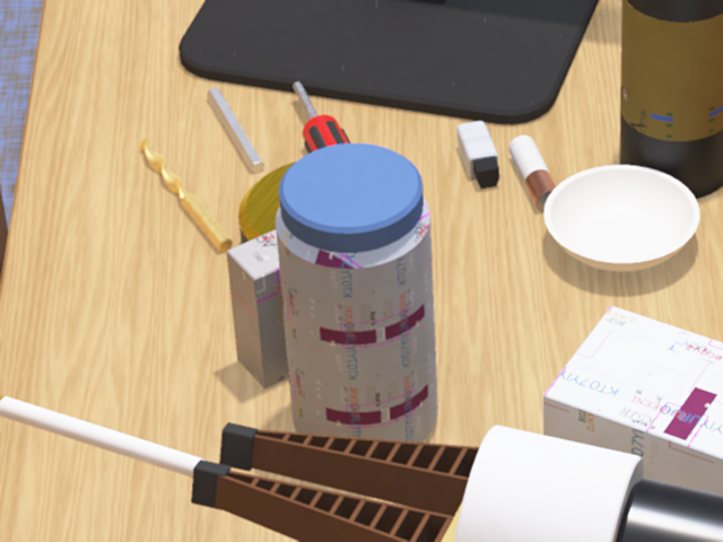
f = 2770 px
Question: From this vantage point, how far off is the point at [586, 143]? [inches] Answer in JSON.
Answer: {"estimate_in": 59.1}

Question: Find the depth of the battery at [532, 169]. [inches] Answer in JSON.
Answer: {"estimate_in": 57.6}

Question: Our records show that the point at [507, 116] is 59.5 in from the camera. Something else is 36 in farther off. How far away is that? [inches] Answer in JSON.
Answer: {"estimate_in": 95.5}

